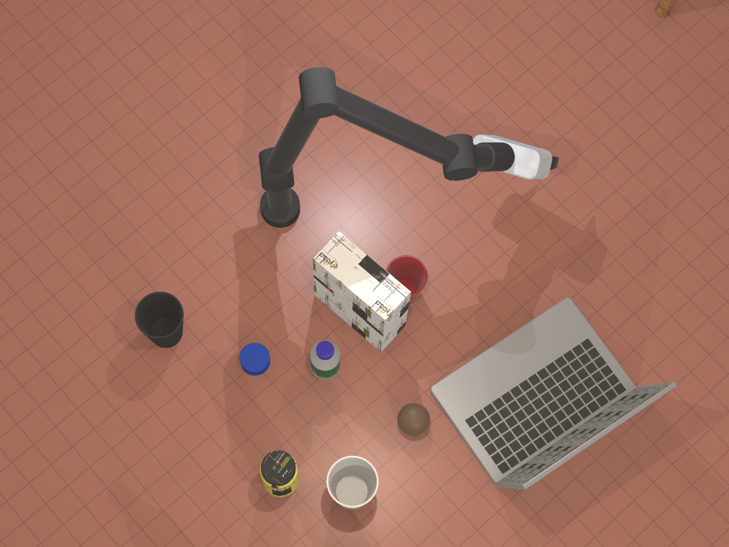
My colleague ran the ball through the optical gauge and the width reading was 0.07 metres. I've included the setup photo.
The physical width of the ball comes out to 0.07 metres.
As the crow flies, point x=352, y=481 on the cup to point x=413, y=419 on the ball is 0.19 metres.
